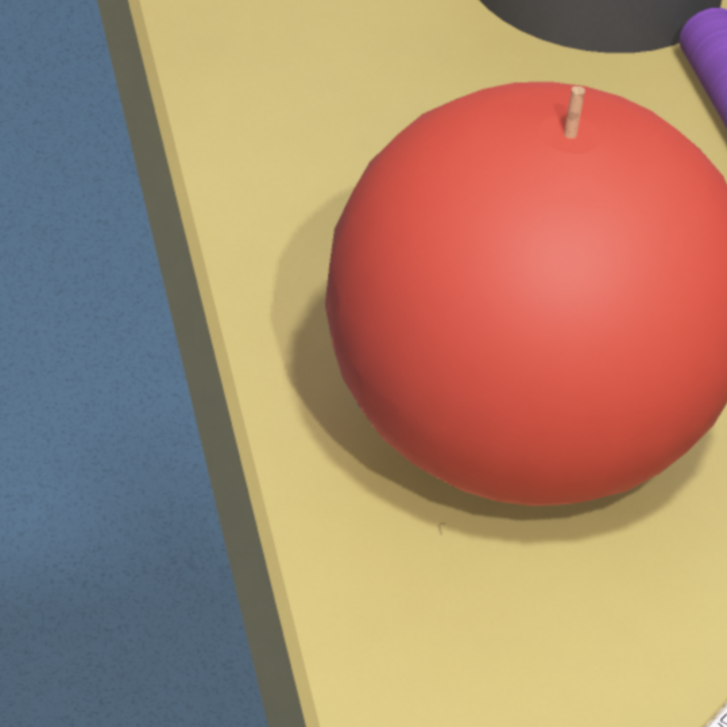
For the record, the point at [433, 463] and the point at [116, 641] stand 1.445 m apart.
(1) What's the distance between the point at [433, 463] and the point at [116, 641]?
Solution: 1.445 m
